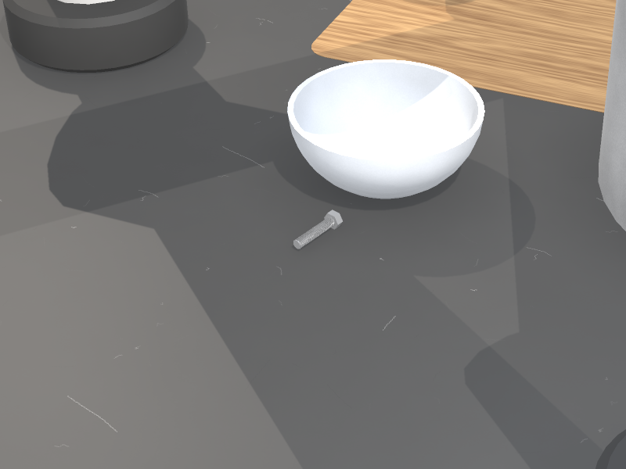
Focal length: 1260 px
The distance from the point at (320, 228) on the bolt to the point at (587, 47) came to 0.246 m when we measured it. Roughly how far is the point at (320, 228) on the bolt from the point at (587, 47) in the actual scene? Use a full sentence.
Between the point at (320, 228) on the bolt and the point at (587, 47), the distance is 0.246 m.
